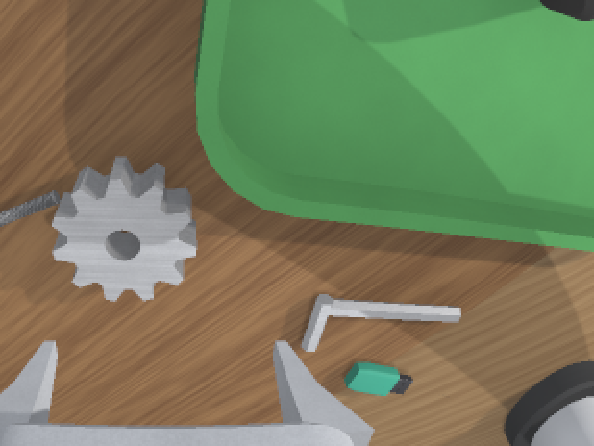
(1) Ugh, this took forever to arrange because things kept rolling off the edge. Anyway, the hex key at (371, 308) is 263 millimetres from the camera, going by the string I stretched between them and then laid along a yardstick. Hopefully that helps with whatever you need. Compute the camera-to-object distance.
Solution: 263 millimetres
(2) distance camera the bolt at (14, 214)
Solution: 202 millimetres
